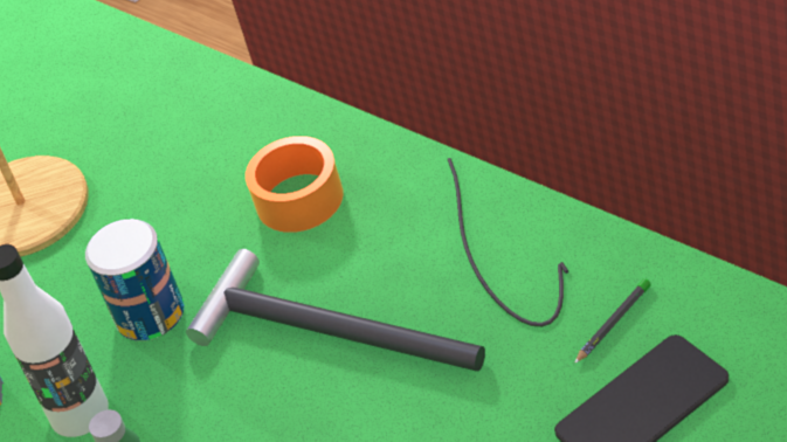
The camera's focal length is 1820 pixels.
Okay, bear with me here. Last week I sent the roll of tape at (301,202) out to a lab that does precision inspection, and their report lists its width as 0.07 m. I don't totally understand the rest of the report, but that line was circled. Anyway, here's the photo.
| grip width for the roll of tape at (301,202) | 0.07 m. |
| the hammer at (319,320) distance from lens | 1.35 m. |
